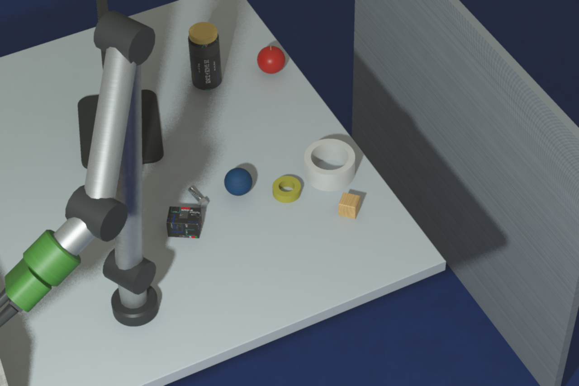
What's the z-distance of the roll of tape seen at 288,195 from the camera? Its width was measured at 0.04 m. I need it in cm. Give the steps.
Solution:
Physical size = 4.0 cm (given)
Edge pixels: (272, 189), (300, 189)
Size in pixels = 300 - 272 = 28 px
Focal length ≈ 1340 px
Depth = focal length * physical size / size in pixels = 1340 * 4.0 / 28 = 191.4 cm
